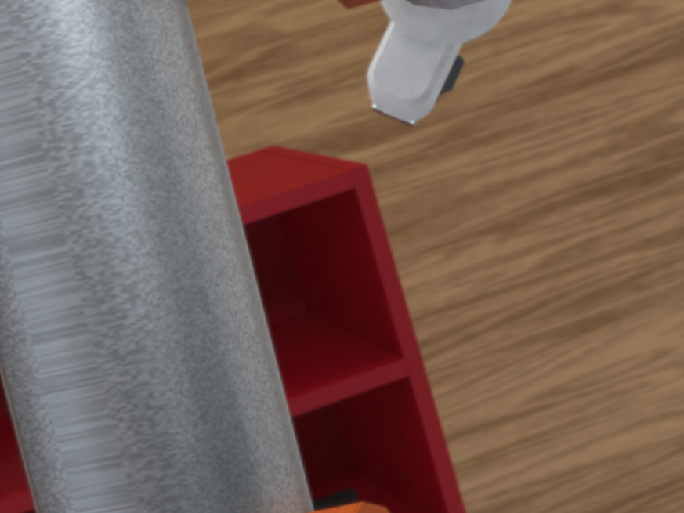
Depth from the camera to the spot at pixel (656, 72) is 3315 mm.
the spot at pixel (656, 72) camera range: 3315 mm.
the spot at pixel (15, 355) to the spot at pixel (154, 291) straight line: 49 mm.
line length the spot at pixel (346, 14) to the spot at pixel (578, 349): 660 mm.
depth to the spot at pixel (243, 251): 632 mm.
